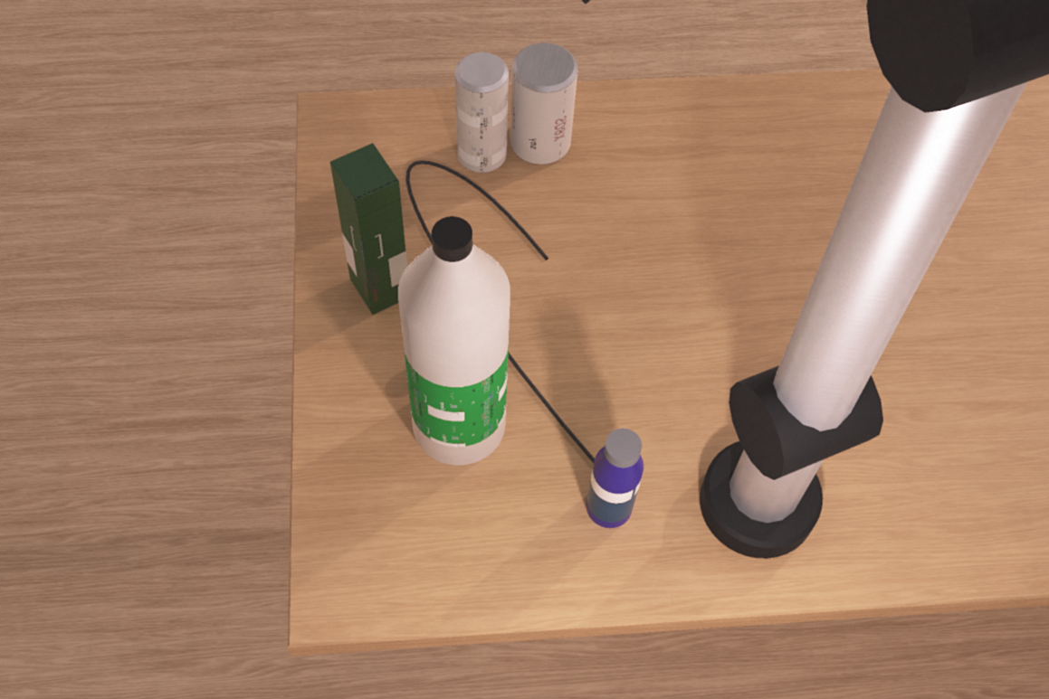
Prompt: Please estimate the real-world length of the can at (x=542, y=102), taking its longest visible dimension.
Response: around 5.1in

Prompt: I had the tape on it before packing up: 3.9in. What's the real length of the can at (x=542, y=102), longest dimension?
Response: 3.9in

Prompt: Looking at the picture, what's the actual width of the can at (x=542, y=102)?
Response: around 1.9in

